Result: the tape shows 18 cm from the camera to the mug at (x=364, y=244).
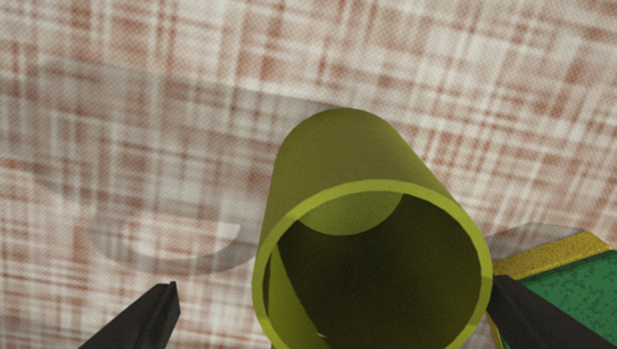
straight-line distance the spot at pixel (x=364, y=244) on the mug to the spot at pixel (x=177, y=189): 9 cm
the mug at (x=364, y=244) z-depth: 18 cm
